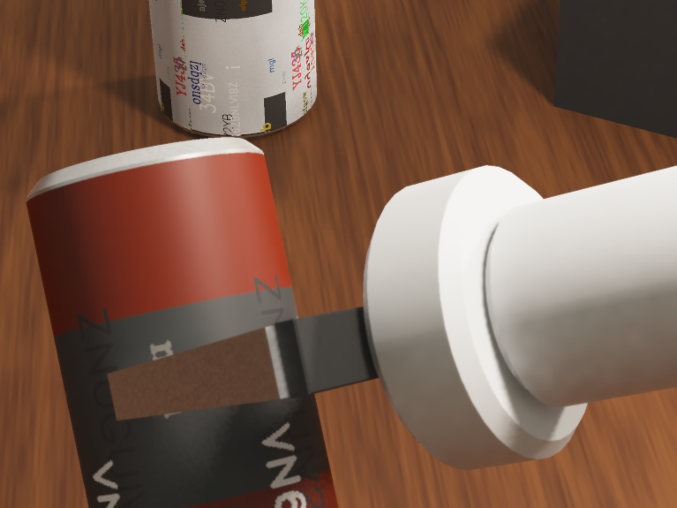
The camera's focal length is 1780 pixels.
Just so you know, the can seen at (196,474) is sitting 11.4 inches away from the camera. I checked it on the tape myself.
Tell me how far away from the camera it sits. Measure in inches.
11.4 inches.
